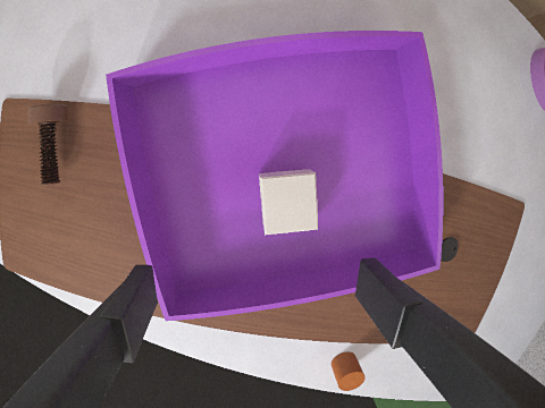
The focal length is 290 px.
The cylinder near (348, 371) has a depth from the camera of 27.4 centimetres.
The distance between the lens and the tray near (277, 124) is 23.6 centimetres.
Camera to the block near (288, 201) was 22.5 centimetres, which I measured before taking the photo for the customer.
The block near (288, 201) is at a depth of 22.5 centimetres.
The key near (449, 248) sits 28.1 centimetres from the camera.
